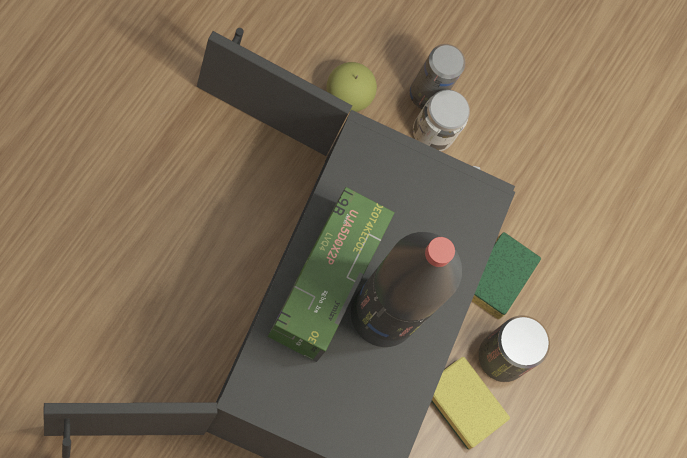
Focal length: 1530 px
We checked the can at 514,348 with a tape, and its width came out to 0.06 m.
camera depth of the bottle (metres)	1.47
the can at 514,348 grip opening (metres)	0.06
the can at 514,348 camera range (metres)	1.75
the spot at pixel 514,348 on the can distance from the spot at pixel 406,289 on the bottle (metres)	0.32
